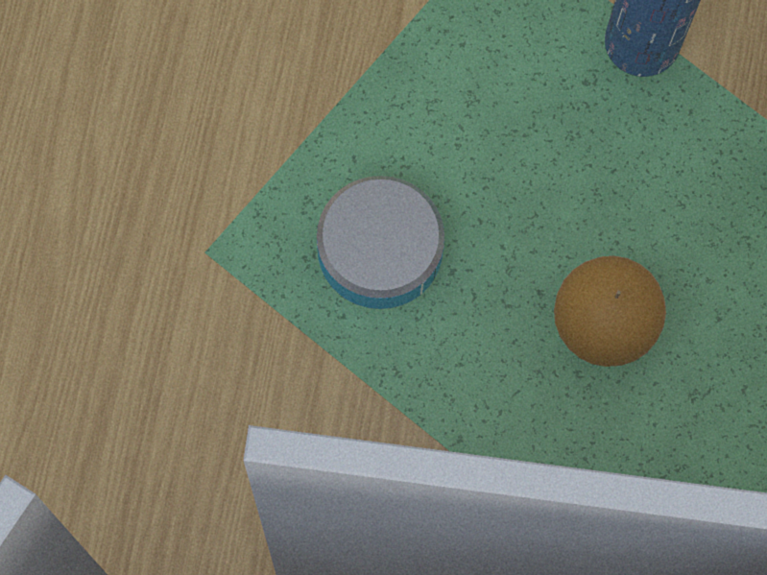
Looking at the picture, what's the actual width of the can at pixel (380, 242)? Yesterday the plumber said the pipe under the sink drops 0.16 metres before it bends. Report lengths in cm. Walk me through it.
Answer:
Distance from the camera ≈ 125.0 cm
Endpoints: (317, 242), (443, 242)
Size in the image = 443 − 317 = 126 px
Focal length ≈ 1890 px
True size = distance from the camera × size in the image / focal length = 125.0 × 126 / 1890 = 8.3 cm
